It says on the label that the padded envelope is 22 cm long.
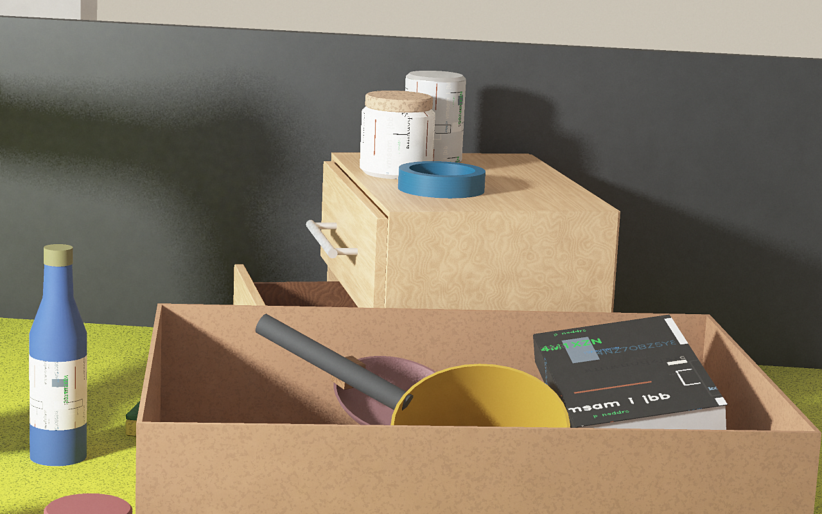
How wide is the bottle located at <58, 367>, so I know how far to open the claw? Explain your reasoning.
Depth ≈ 191.9 cm
Endpoints: (29, 355), (87, 355)
Size in pixels = 87 - 29 = 58 px
Focal length ≈ 1820 px
Physical size = depth × size in pixels / focal length = 191.9 × 58 / 1820 = 6.1 cm
